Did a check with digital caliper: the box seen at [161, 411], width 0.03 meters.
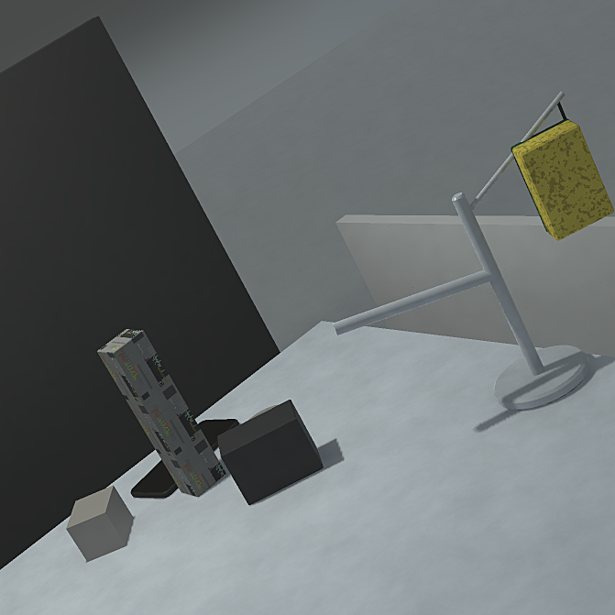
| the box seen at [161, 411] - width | 0.03 meters |
